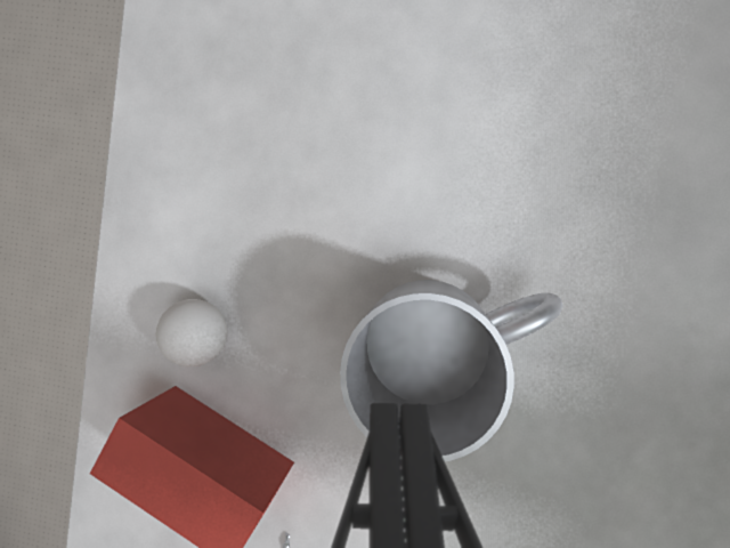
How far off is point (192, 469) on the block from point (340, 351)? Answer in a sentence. That's roughly 11 centimeters.
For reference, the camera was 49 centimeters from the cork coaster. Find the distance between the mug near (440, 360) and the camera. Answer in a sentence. I'd estimate 30.2 centimeters.
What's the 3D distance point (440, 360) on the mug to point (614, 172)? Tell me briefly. ~15.3 centimeters
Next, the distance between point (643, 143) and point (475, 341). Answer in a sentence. They're about 15.3 centimeters apart.
